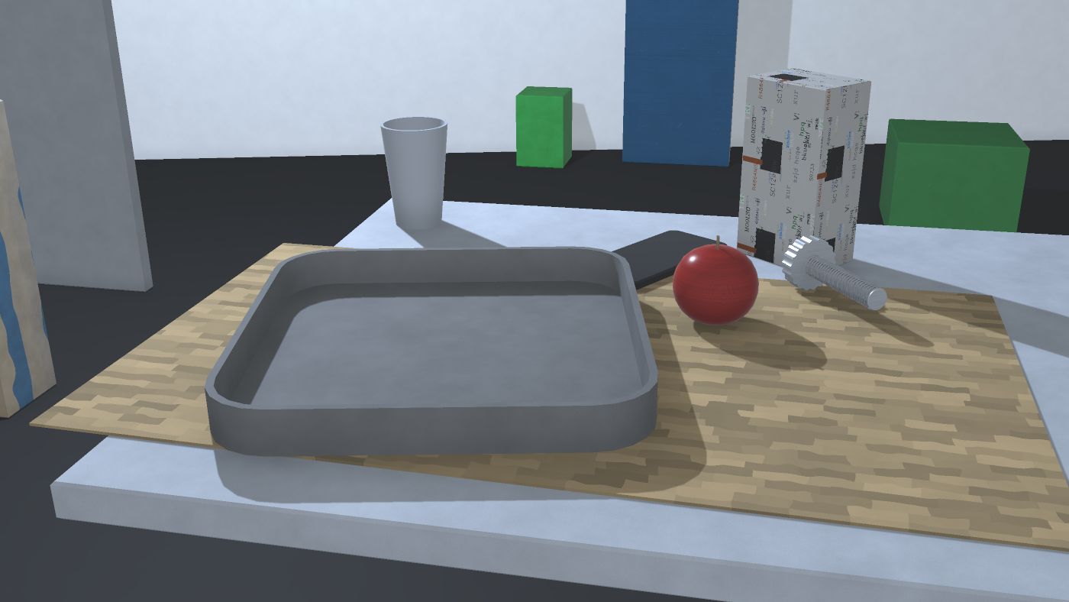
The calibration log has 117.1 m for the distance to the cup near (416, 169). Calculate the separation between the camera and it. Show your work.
117.1 m can't be right, so I'll go by the picture.
Actual size ≈ 12.4 cm
Edge pixels: (413, 116), (413, 229)
Size in pixels = 229 − 116 = 113 px
Focal length ≈ 1090 px
Depth = focal length × actual size ÷ size in pixels = 1090 × 12.4 ÷ 113 = 119.6 cm
